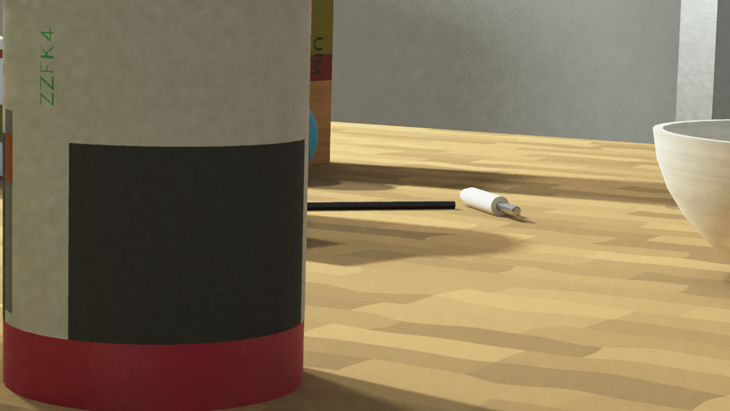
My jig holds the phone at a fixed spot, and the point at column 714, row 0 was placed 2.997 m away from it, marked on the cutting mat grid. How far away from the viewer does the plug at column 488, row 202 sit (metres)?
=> 0.729
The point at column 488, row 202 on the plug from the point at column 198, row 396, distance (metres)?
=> 0.365
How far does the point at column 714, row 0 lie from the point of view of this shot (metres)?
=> 2.997
